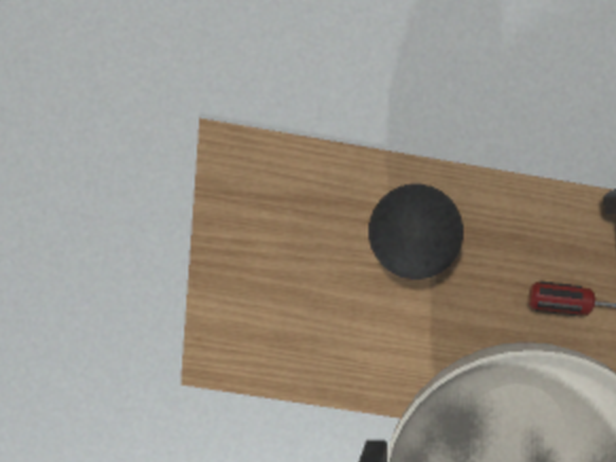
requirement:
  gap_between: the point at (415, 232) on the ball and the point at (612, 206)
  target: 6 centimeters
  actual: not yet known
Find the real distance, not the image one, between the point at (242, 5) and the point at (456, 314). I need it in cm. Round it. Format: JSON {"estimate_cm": 27}
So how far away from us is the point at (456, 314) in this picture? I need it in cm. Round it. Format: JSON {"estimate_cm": 47}
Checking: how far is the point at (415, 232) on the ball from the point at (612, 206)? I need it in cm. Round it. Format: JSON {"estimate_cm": 14}
